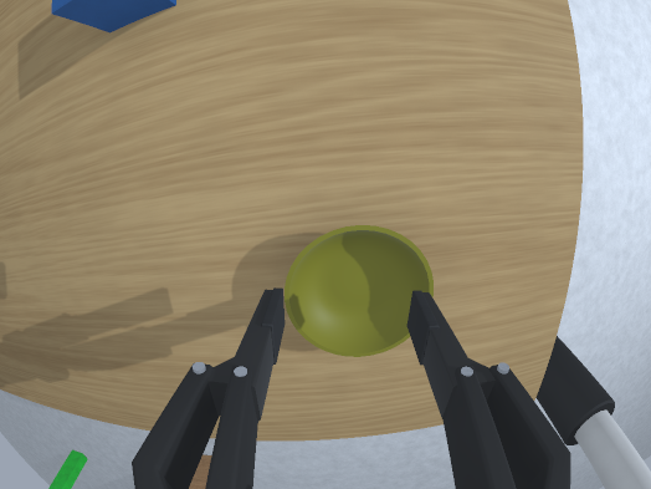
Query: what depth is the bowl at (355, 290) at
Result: It's about 21.9 centimetres away.
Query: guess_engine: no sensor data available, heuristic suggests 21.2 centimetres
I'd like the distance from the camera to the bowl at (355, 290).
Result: That's 21.9 centimetres.
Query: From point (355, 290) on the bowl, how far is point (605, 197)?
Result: approx 145.4 centimetres
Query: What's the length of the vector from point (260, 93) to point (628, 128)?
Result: That's roughly 160.7 centimetres.
